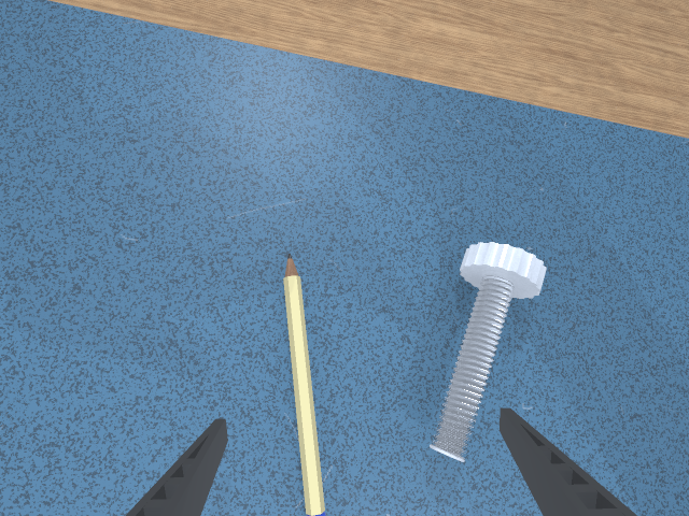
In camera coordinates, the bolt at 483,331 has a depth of 19.1cm.
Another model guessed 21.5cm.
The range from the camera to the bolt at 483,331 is 19.1cm.
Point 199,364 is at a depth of 19.1cm.
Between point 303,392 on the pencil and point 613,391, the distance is 16.4cm.
